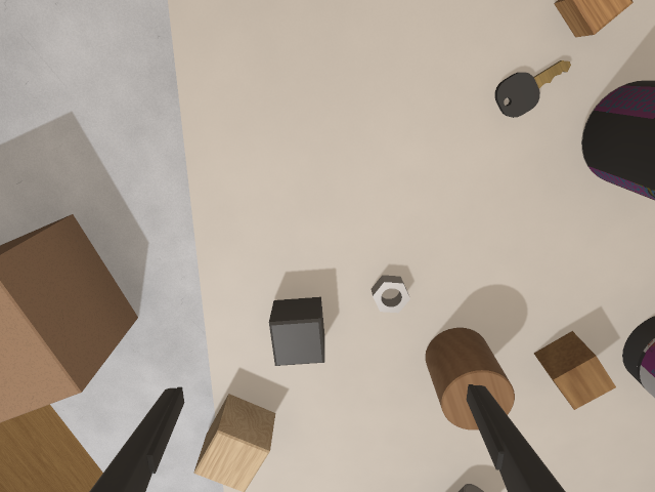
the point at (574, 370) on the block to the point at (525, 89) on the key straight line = 6.3 in.
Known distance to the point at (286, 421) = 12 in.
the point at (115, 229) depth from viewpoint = 10.2 in.
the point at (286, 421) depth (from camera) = 12 in.
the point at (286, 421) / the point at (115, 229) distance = 6.4 in.
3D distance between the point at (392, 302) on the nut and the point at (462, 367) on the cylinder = 2 in.
